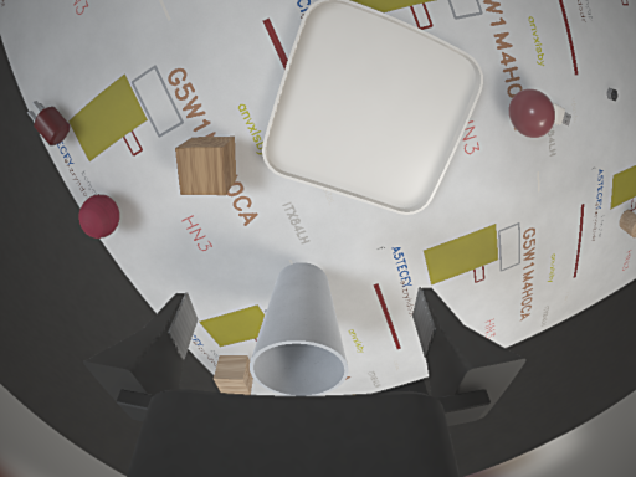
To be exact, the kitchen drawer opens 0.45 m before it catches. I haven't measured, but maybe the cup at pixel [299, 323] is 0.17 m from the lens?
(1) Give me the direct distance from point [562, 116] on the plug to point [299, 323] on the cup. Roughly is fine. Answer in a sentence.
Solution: The distance from point [562, 116] on the plug to point [299, 323] on the cup is 0.3 m.
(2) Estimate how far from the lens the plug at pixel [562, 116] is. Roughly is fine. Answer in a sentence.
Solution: The distance between the lens and the plug at pixel [562, 116] is 0.22 m.
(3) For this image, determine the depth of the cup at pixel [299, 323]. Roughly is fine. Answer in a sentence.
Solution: The z-distance from the camera to the cup at pixel [299, 323] is 0.22 m.
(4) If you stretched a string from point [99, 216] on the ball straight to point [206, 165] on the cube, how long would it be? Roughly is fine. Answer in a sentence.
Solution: In the real scene, point [99, 216] on the ball and point [206, 165] on the cube are separated by 0.12 m, point to point.
